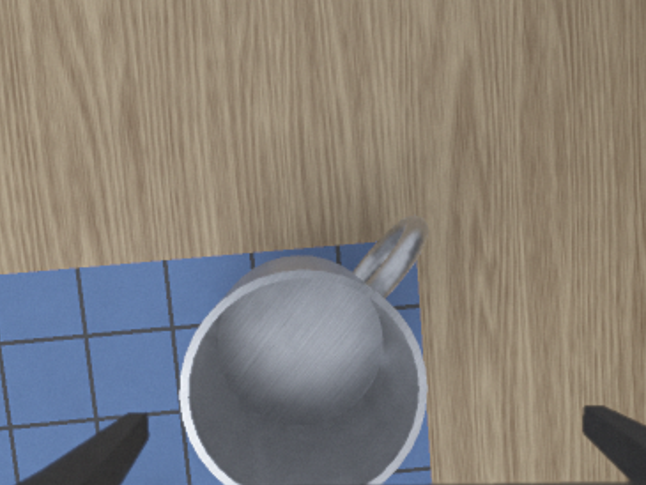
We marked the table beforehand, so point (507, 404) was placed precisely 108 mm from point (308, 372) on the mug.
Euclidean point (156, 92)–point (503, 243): 192 mm
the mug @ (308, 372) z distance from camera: 291 mm
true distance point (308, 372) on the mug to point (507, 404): 108 mm
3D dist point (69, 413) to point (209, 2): 219 mm
